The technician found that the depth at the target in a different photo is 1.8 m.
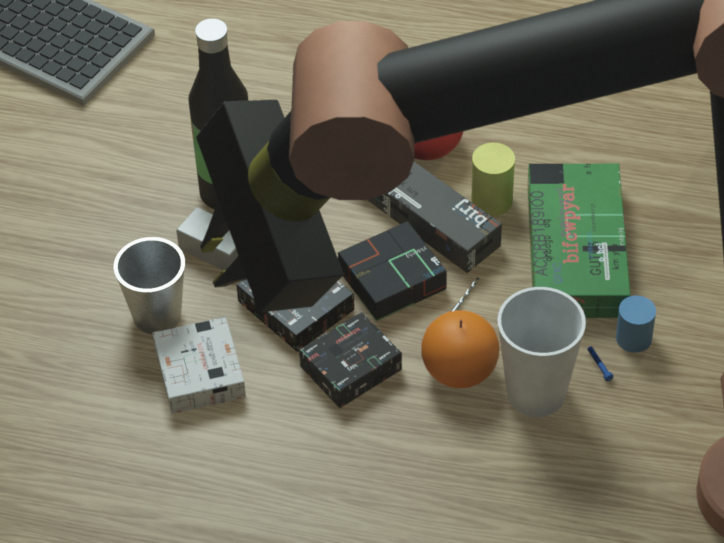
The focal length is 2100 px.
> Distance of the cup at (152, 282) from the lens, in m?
2.09 m from the camera.
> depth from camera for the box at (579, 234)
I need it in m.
It's about 2.1 m away.
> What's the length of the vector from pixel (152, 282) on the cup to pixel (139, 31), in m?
Looks like 0.37 m.
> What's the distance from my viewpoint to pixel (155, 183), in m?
2.21 m, roughly.
